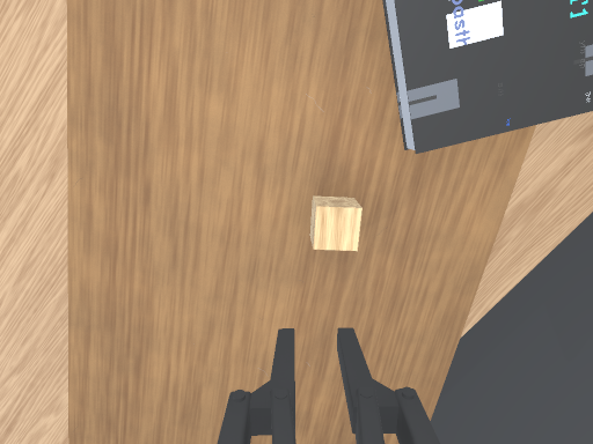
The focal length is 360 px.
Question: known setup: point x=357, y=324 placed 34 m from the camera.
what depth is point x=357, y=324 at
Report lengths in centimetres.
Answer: 34 m can't be right. It looks like about 34.1 centimeters.

